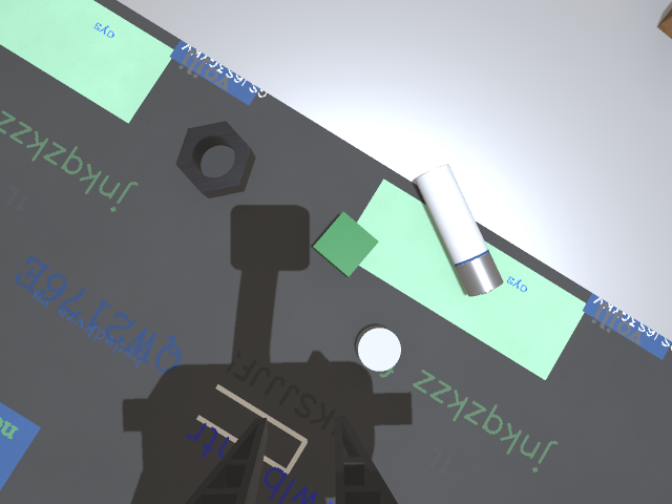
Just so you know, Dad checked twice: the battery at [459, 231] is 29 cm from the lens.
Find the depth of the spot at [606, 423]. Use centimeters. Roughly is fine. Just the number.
31

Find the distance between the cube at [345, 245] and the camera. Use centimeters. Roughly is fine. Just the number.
28

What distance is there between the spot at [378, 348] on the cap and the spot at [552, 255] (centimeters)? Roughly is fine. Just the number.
13

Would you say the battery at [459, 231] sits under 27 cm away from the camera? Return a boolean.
false

